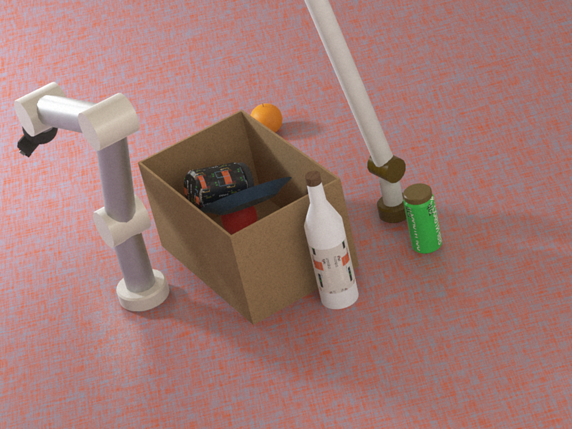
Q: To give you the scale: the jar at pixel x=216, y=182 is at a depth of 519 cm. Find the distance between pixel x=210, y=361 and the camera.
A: 496 cm.
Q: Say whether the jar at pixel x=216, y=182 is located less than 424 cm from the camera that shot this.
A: No.
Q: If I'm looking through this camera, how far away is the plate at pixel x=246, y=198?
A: 508 cm.
